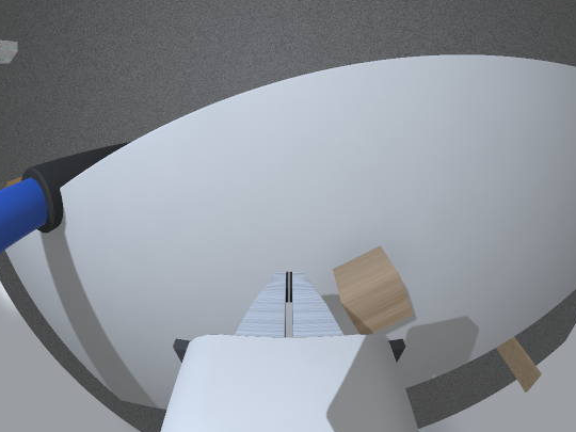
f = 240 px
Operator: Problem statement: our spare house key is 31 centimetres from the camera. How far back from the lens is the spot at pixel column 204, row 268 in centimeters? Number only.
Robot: 23.7
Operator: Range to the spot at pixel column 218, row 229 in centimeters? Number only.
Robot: 22.1
